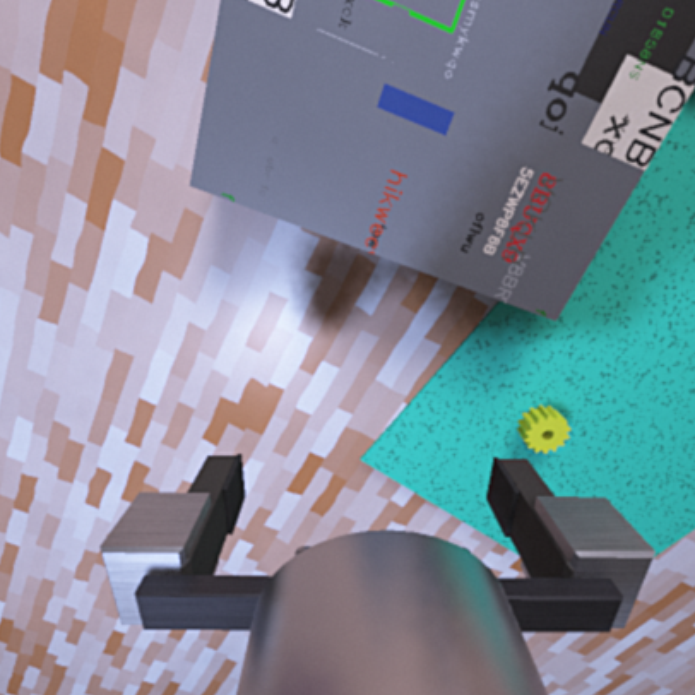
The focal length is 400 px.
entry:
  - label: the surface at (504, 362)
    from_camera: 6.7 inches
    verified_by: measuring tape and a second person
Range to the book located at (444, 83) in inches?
4.7 inches
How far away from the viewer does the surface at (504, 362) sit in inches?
6.7 inches
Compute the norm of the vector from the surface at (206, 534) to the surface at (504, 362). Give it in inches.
5.4 inches
